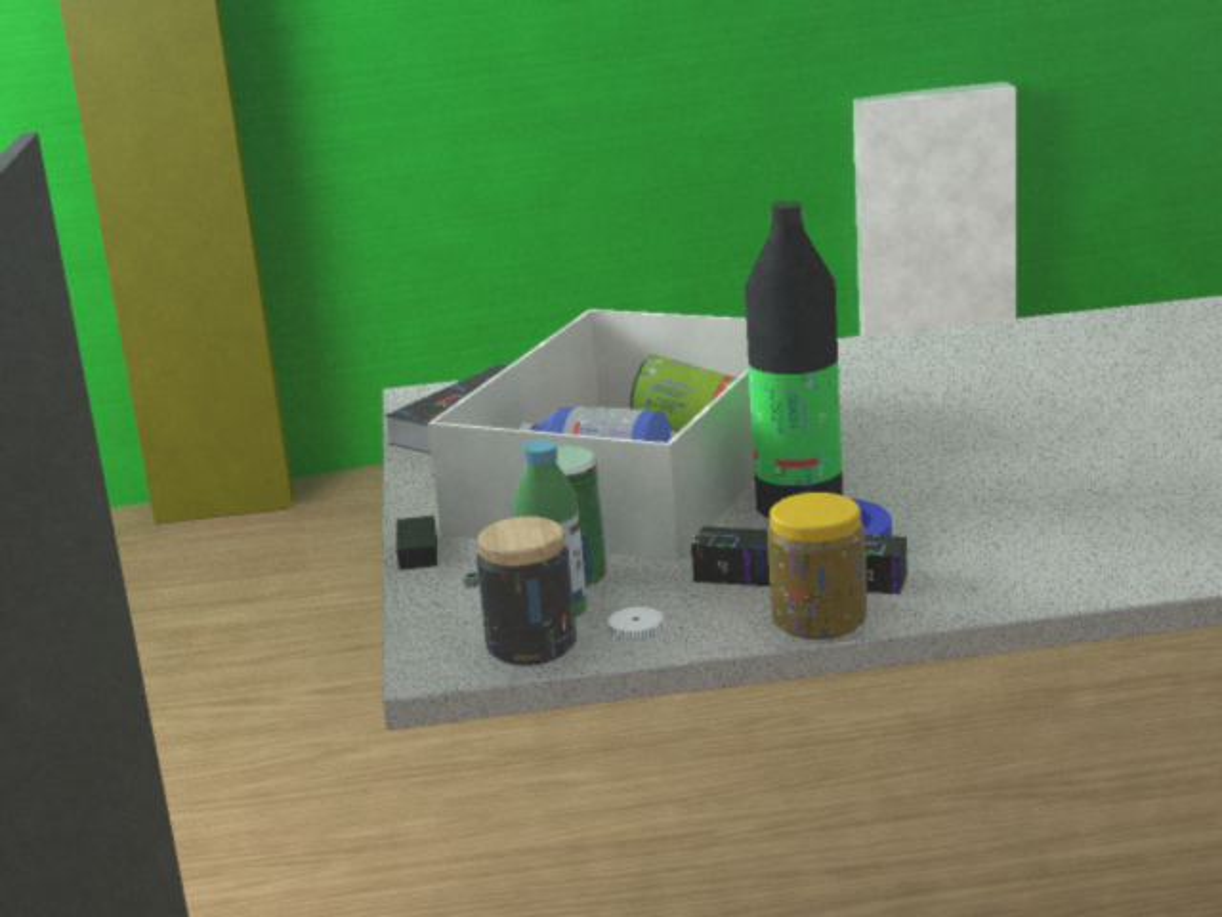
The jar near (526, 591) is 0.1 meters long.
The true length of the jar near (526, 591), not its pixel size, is 0.1 meters.
